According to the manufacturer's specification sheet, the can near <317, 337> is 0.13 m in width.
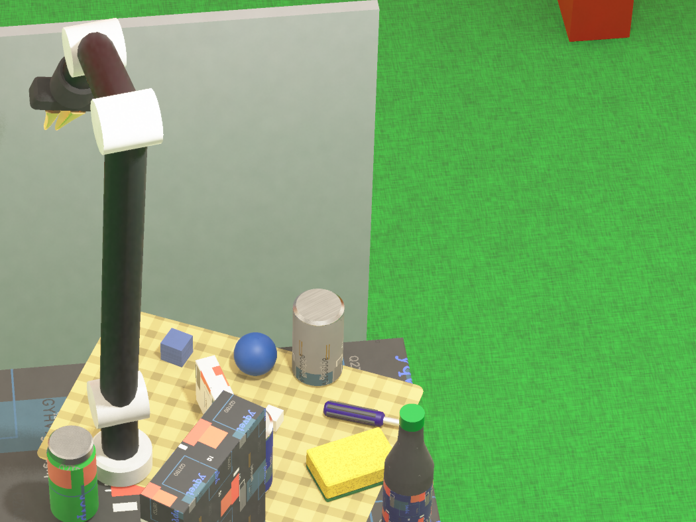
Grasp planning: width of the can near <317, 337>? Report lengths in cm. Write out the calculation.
True size = 13.0 cm (your figure)
Answer: 13.0 cm
